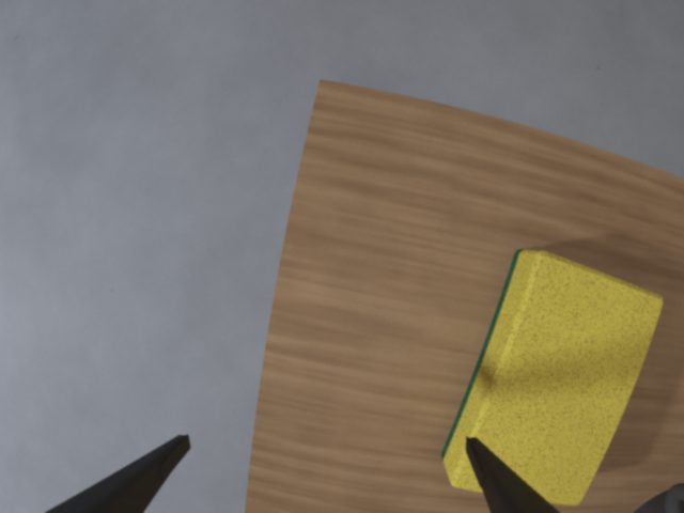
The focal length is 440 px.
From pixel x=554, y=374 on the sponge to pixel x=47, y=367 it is 271 mm.
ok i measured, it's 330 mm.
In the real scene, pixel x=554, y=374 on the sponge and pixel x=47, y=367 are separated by 330 mm, point to point.
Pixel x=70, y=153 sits 256 mm from the camera.
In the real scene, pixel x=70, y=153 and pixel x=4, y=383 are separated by 185 mm, point to point.
